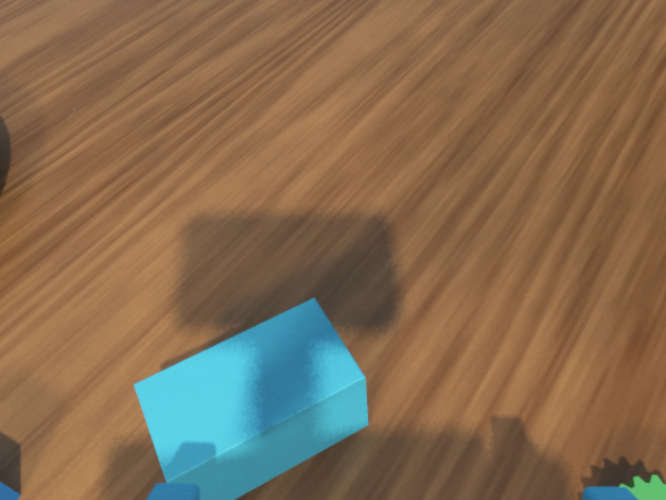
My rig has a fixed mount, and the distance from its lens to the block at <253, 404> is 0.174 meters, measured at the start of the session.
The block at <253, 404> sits 0.174 meters from the camera.
